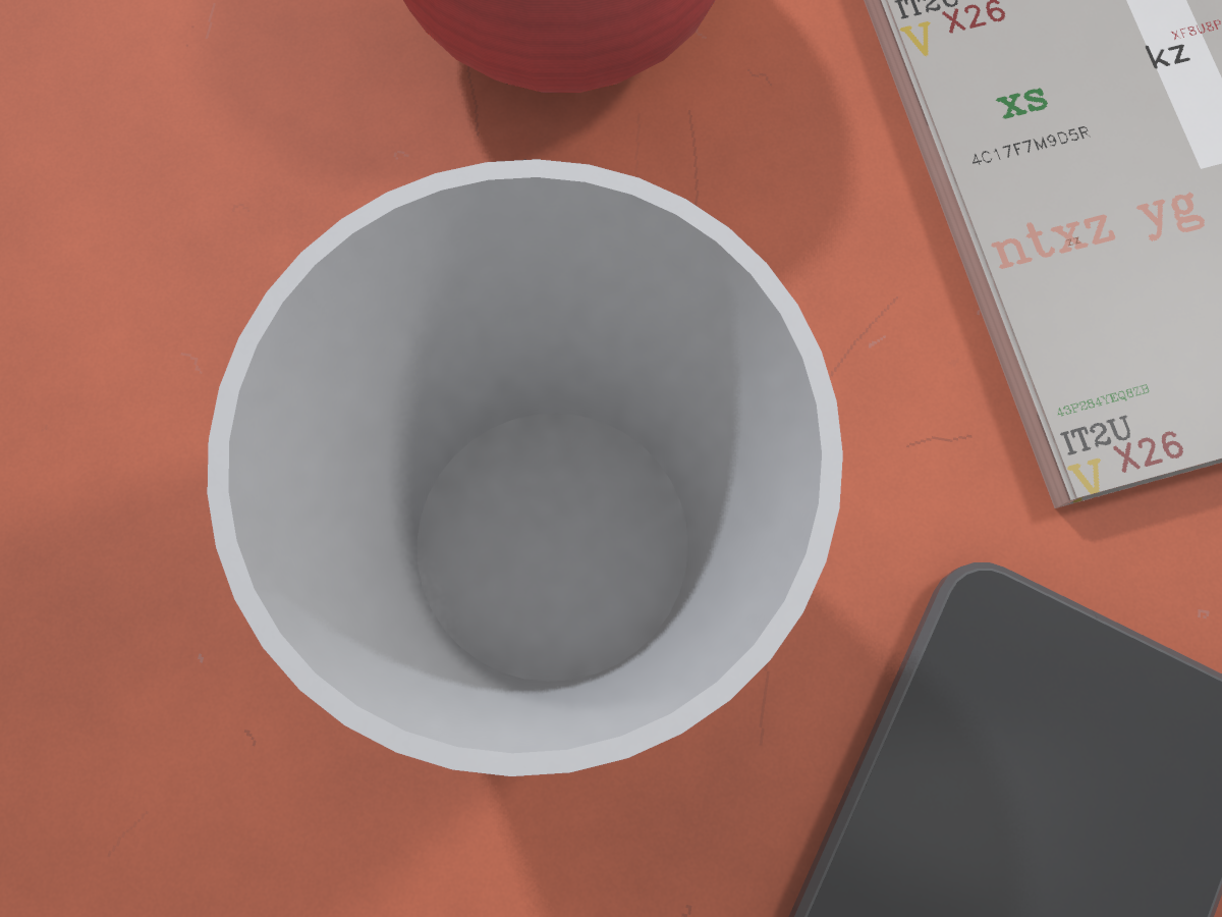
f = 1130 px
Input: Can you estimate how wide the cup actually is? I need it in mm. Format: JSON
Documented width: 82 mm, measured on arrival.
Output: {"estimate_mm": 82}
